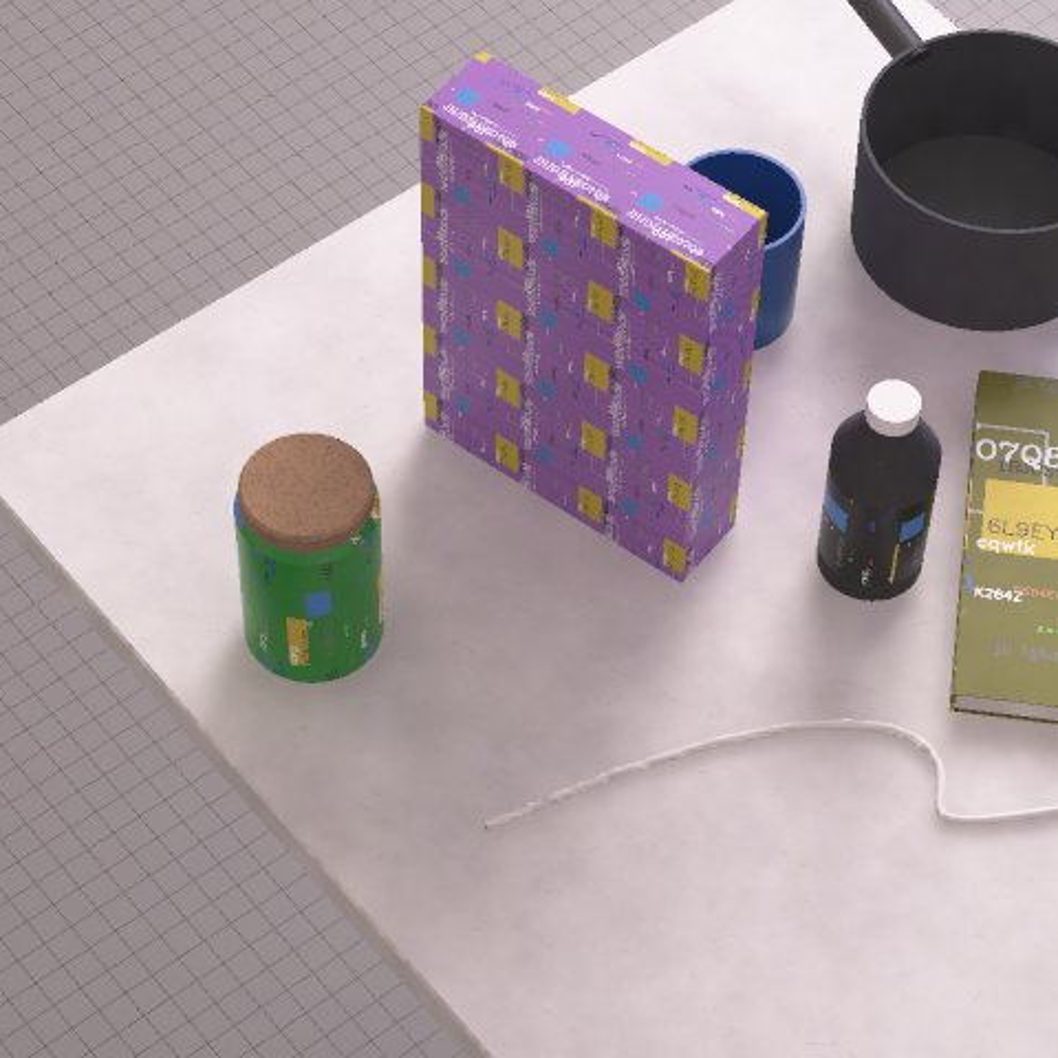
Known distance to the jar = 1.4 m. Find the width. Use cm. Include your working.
Distance = 140.0 cm, as given
Opposite edges: (238, 560), (379, 555)
Apparent size = √((379 - 238)² + (560 - 555)²) = 141 px
Focal length ≈ 3500 px
True size = distance × apparent size / focal length = 140.0 × 141 / 3500 = 5.6 cm
